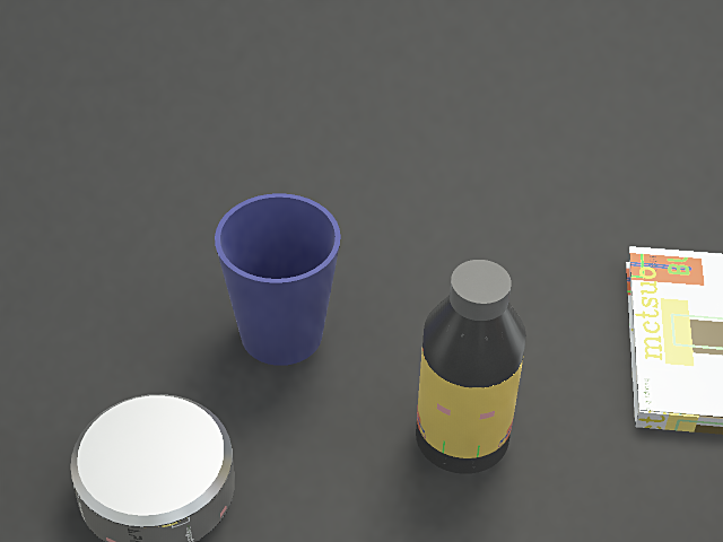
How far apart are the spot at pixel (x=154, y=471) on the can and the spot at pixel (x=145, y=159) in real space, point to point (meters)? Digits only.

0.29

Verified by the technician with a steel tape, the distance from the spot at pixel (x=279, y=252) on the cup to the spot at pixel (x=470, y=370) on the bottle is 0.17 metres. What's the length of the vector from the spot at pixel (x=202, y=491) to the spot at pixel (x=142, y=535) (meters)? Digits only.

0.04

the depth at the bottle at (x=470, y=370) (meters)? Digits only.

0.68

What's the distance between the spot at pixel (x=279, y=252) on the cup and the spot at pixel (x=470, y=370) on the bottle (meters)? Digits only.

0.17

